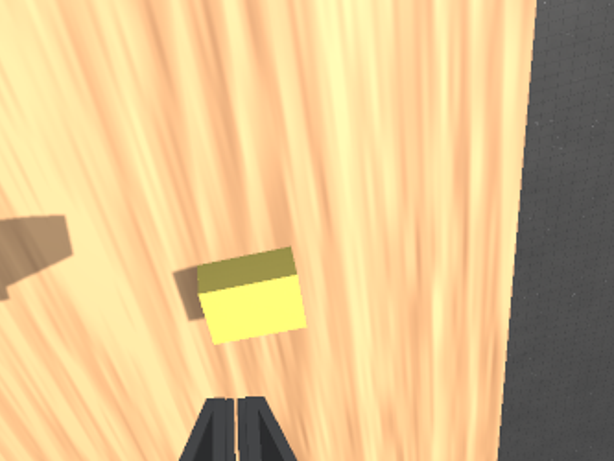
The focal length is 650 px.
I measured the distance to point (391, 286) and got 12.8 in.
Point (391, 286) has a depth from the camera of 12.8 in.
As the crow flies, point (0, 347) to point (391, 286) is 7.9 in.
